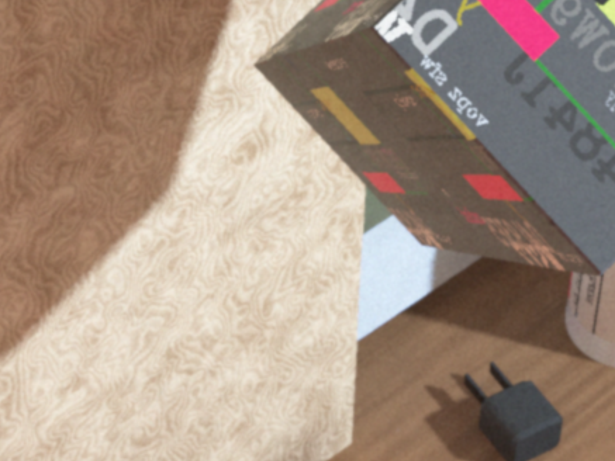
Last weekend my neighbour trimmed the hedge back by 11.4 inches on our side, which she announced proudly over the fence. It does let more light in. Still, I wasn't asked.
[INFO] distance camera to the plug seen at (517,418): 41.7 inches
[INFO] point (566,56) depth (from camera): 22.9 inches
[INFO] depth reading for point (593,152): 23 inches
